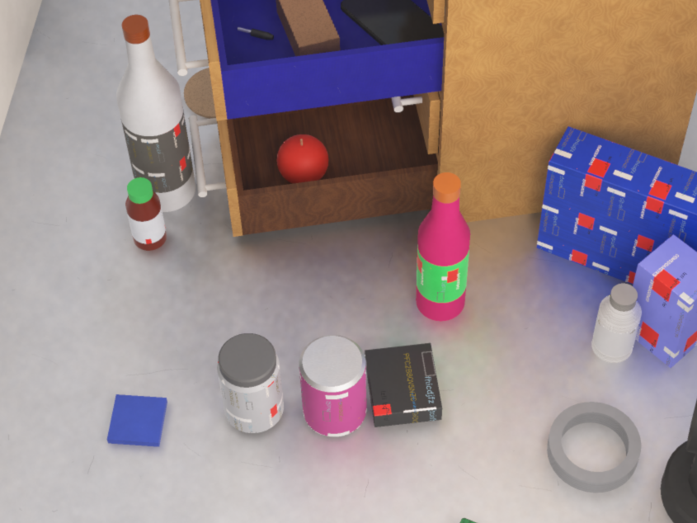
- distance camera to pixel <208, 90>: 2 m
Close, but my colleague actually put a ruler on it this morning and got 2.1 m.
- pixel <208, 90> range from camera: 2.1 m
